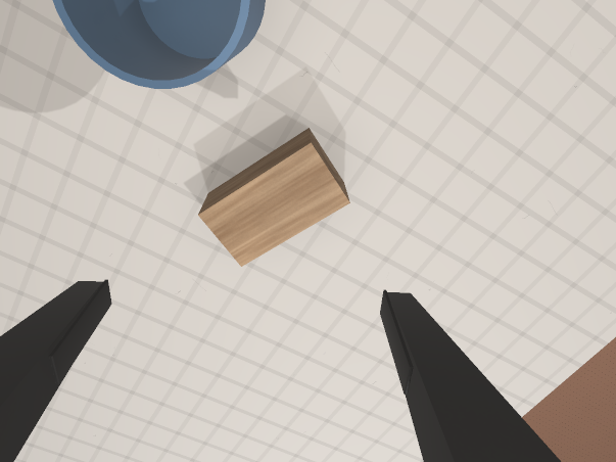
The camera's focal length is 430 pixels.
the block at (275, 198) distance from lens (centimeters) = 24
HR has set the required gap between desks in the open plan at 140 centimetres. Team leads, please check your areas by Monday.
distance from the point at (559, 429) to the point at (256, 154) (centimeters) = 167
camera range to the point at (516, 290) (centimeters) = 31
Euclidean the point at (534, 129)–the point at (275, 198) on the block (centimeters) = 16
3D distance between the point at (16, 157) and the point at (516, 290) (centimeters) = 34
